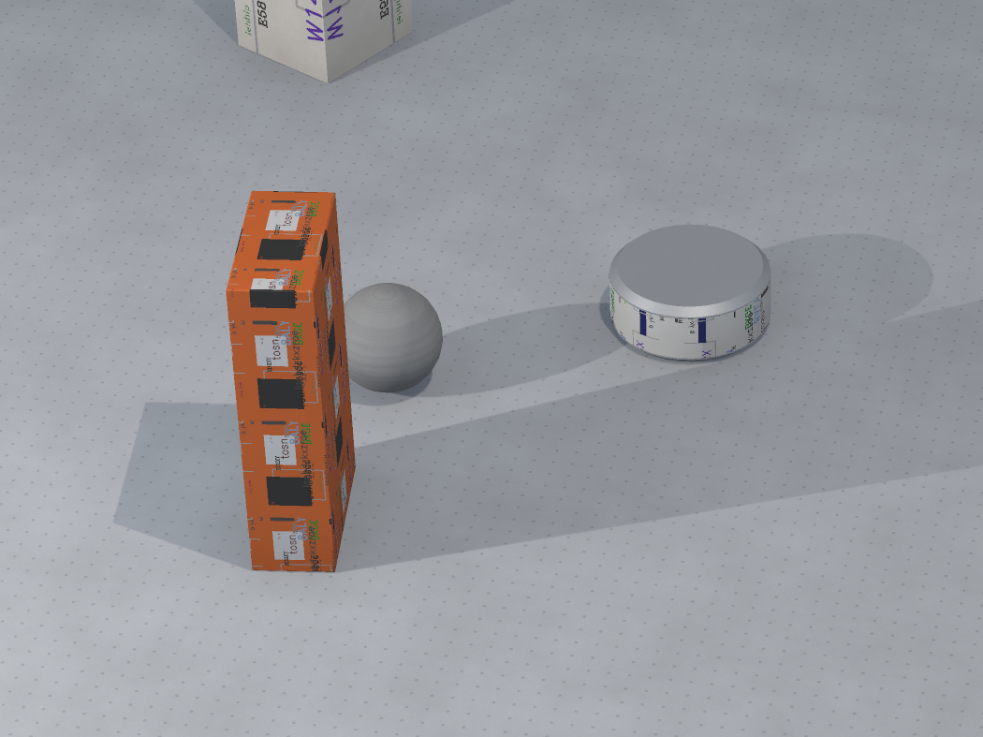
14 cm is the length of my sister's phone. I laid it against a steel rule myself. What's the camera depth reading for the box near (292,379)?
About 185 cm.

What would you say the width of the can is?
About 8 cm.

